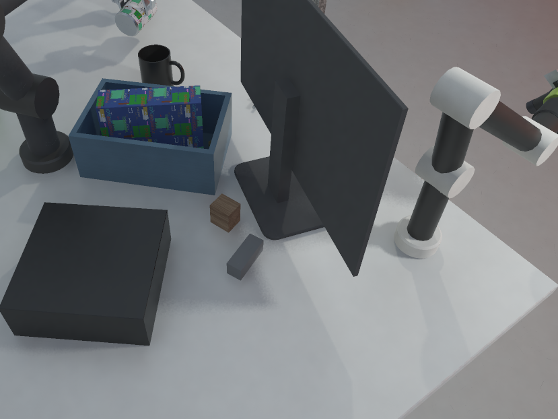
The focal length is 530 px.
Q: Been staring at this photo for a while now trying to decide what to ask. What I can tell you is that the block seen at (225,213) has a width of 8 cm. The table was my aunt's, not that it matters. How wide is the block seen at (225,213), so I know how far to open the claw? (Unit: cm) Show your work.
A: Physical size ≈ 8.0 cm (your figure)
So the width is 8.0 cm.
